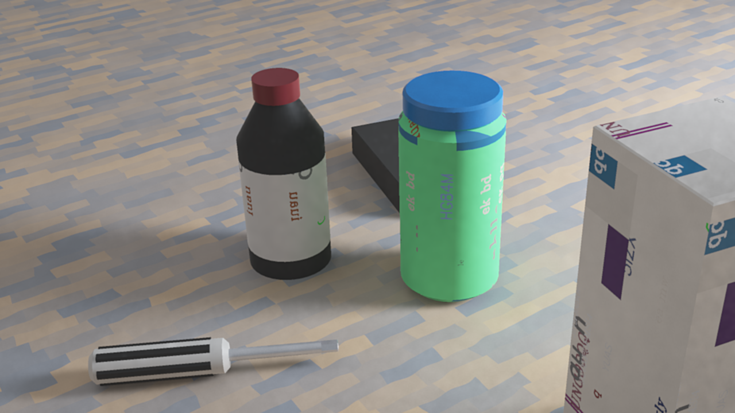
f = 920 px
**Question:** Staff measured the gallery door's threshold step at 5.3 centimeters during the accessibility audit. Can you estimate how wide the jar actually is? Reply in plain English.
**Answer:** The jar measures 6.3 centimeters across.

